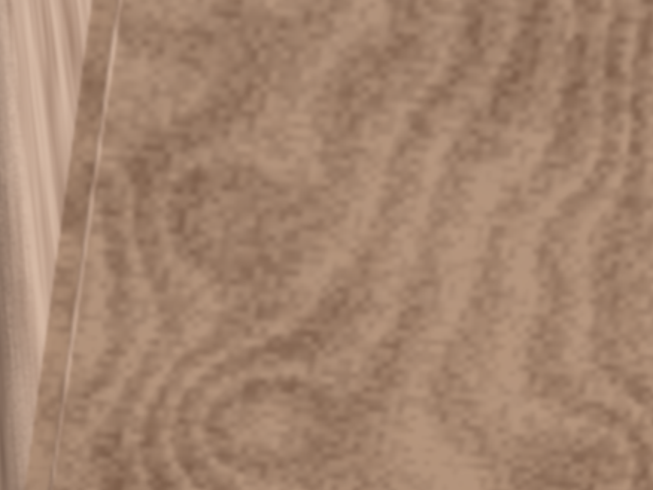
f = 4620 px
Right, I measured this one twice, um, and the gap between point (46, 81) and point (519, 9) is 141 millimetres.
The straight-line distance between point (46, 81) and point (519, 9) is 141 millimetres.
